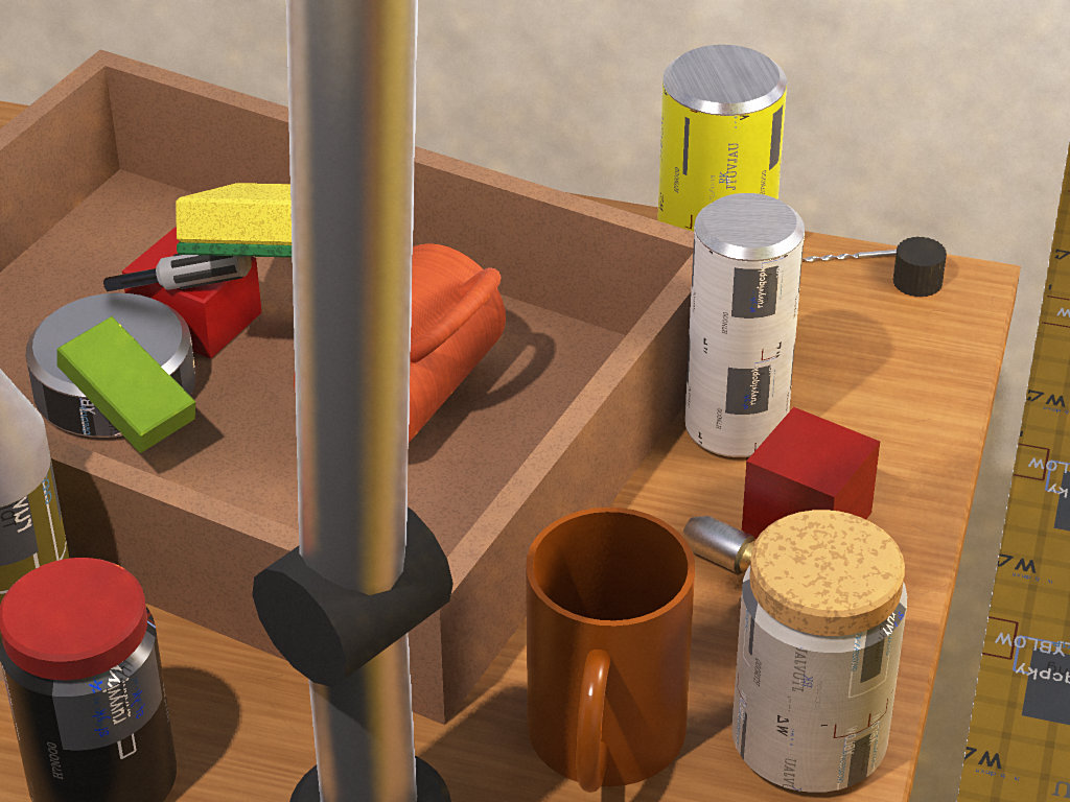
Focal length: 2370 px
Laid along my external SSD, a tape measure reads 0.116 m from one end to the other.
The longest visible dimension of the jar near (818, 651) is 0.125 m.
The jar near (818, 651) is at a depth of 0.981 m.
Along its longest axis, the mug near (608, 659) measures 0.123 m.
